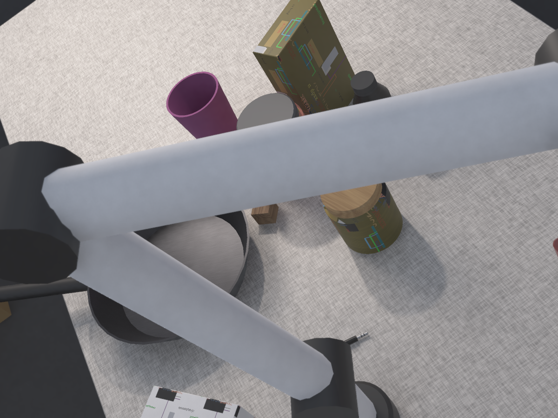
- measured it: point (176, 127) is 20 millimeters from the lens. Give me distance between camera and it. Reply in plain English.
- I think there's been a mix-up: it looks like 1173 millimeters, not 20 millimeters.
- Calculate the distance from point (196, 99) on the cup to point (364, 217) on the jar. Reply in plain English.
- About 358 millimeters apart.
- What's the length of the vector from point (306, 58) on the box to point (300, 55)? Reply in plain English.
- About 14 millimeters.
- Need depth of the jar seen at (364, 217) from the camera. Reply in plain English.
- Maybe 836 millimeters.
